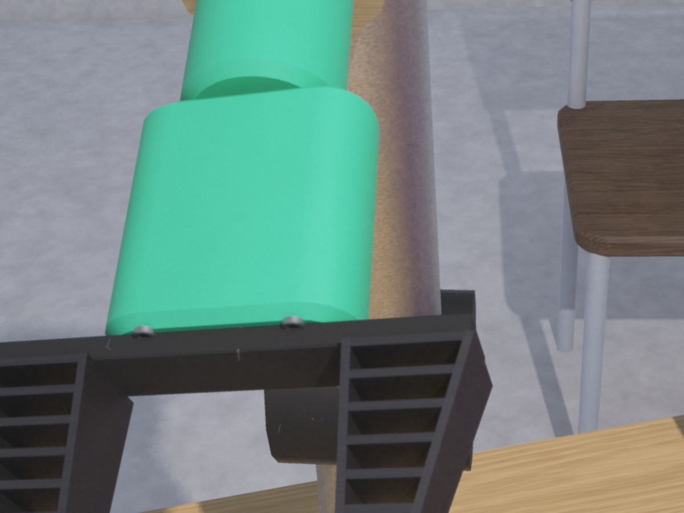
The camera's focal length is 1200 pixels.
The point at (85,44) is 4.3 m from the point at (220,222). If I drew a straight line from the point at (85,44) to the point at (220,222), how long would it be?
It comes to 4.3 m.
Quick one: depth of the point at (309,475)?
2.39 m from the camera.
